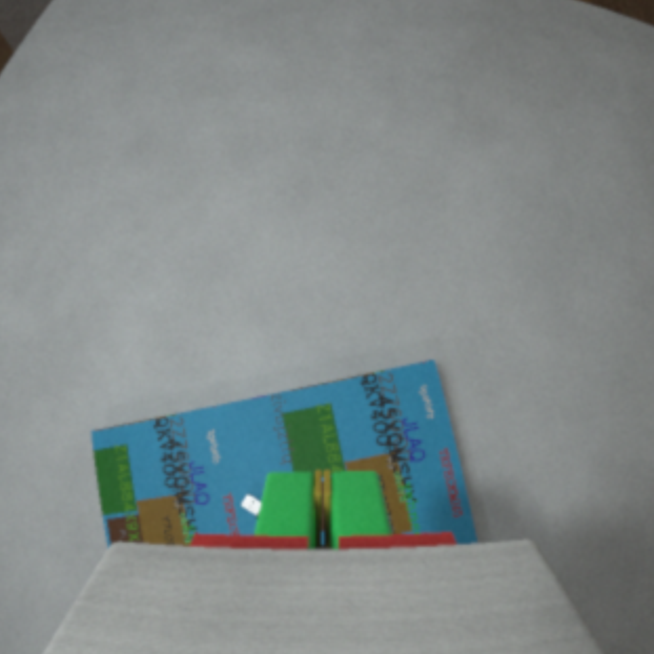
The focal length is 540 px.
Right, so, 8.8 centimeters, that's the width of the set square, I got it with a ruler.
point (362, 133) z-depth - 43.5 centimeters
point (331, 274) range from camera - 39.6 centimeters
